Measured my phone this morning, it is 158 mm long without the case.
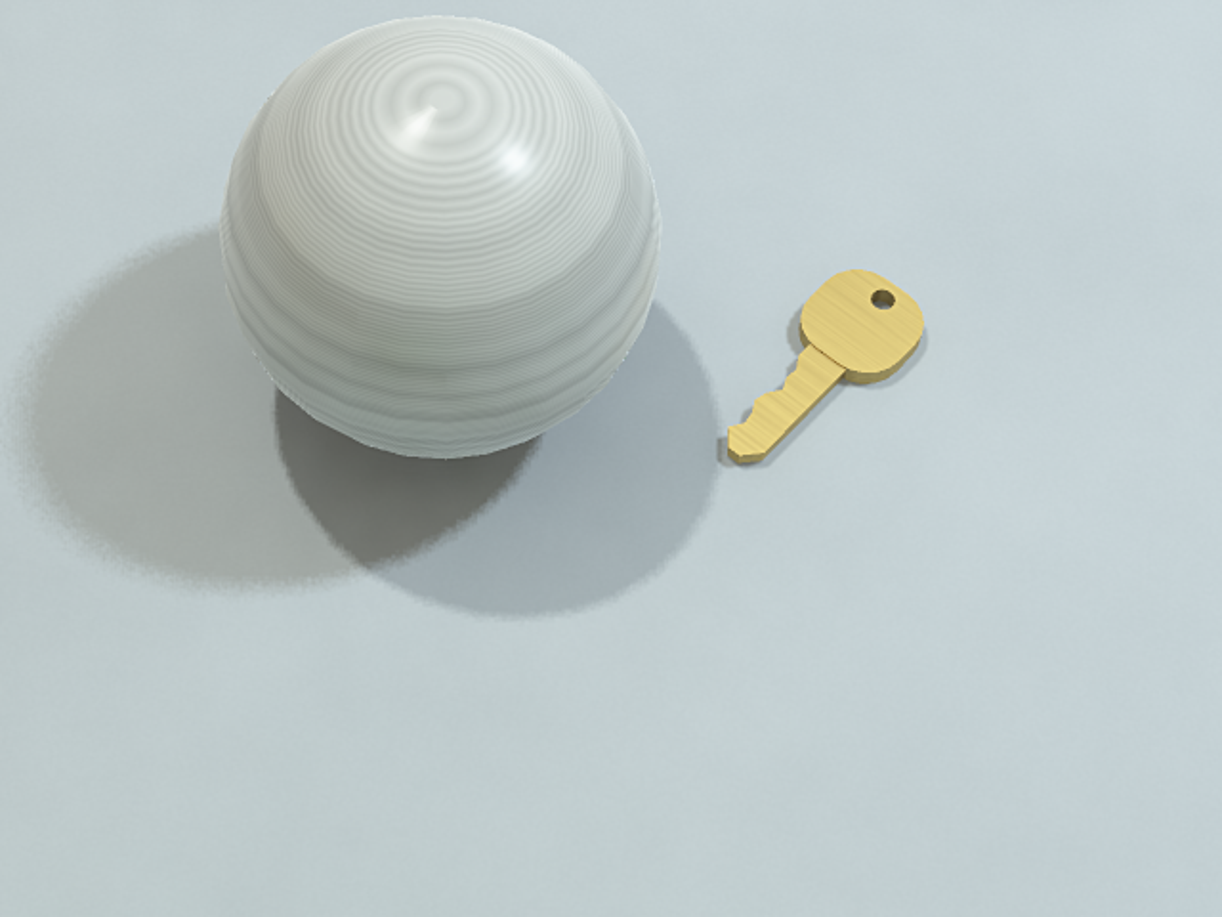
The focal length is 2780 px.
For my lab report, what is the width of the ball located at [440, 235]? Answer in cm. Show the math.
Distance from the camera ≈ 41.0 cm
Opposite edges: (222, 261), (658, 212)
Size in pixels = √((658 − 222)² + (261 − 212)²) = 439 px
Physical size = distance from the camera × size in pixels / focal length = 41.0 × 439 / 2780 = 6.5 cm
